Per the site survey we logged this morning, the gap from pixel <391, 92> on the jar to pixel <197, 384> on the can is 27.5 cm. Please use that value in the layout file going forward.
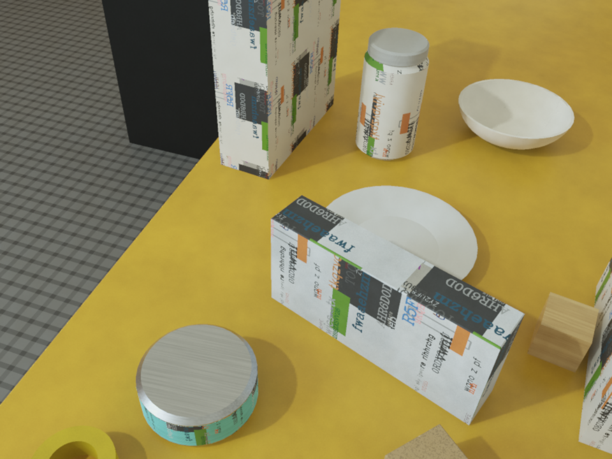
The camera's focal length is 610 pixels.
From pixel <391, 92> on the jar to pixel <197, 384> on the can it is 27.5 cm.
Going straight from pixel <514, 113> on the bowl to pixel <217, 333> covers 38.2 cm.
